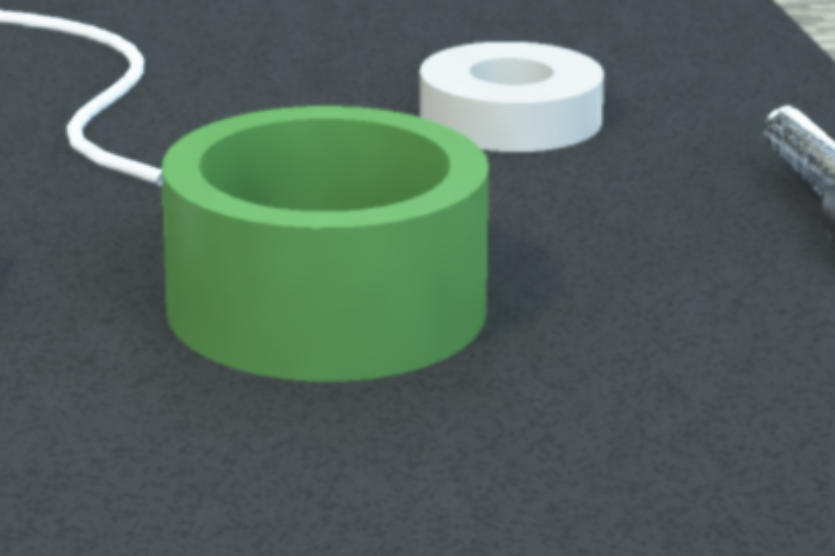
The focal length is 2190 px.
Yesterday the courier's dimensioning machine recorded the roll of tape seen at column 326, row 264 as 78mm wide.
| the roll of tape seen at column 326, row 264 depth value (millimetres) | 510 |
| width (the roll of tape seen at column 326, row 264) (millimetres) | 78 |
